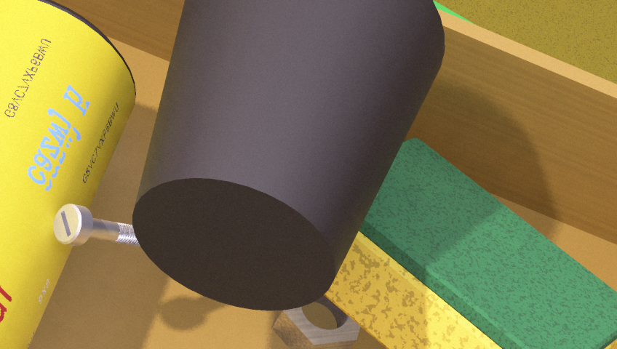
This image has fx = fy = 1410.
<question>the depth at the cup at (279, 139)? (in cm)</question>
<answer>35.8 cm.</answer>
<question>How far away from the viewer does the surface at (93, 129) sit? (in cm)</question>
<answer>41.5 cm.</answer>
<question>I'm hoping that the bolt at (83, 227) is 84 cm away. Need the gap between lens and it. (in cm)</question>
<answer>39 cm.</answer>
